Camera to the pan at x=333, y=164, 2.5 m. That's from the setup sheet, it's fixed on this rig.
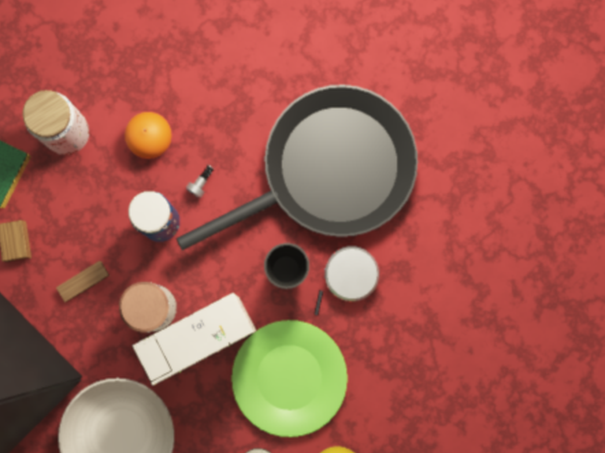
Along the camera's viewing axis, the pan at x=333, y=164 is 2.5 m out.
